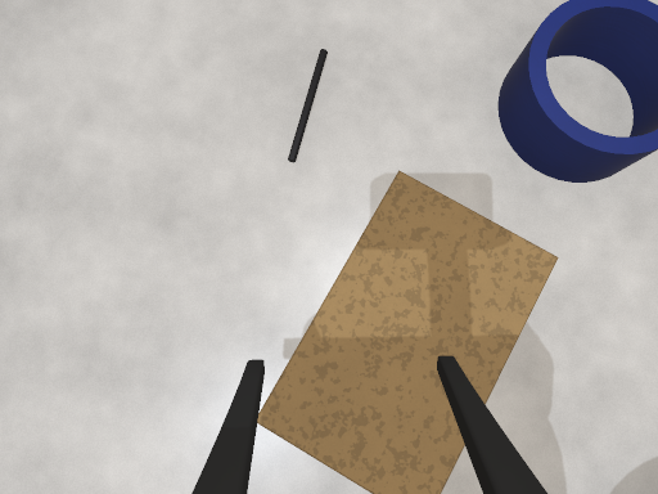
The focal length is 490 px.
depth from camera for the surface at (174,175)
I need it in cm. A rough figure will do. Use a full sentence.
The surface at (174,175) has a depth from the camera of 30 cm.
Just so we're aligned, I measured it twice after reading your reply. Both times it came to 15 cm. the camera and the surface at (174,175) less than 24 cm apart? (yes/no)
yes
